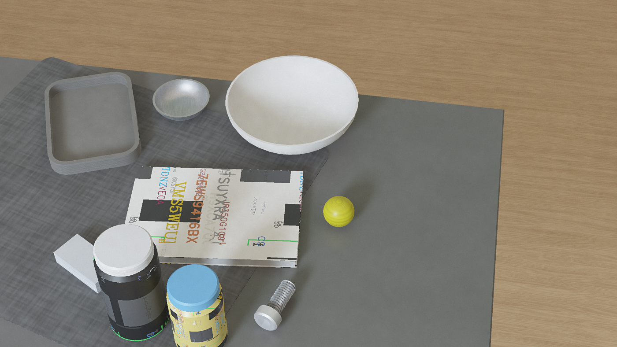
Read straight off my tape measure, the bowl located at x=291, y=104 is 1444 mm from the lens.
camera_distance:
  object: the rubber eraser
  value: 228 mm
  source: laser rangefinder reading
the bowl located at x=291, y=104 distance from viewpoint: 1444 mm
